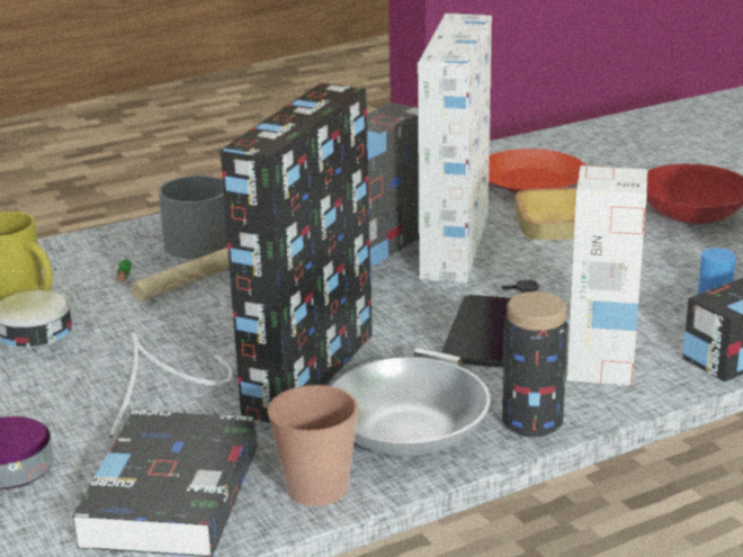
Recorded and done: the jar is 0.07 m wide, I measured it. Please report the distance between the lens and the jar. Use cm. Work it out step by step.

Real span ≈ 7.0 cm (from the question)
Edge pixels: (503, 363), (565, 366)
Span in the image = √((565 − 503)² + (366 − 363)²) = 62 px
Focal length ≈ 1430 px
Depth = focal length × real span / span in the image = 1430 × 7.0 / 62 = 161.5 cm
